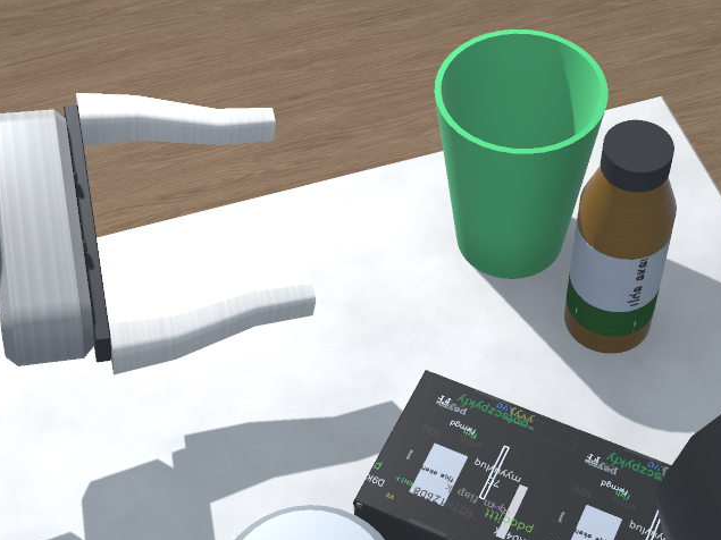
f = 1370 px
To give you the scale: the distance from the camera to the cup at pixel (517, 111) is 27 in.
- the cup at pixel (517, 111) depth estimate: 27 in
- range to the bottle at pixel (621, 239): 23.6 in
